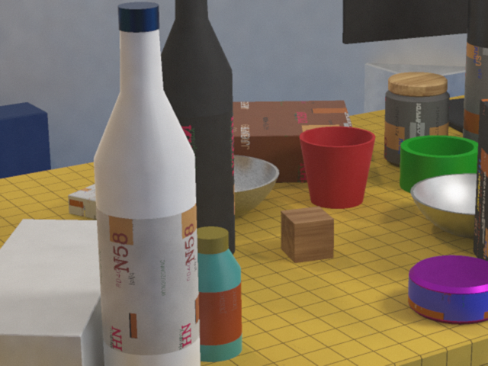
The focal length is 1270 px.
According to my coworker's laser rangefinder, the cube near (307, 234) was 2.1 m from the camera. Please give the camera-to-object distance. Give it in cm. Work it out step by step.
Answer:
Depth = 210.0 cm (as stated)
No estimate is needed, so the answer is 210.0 cm.
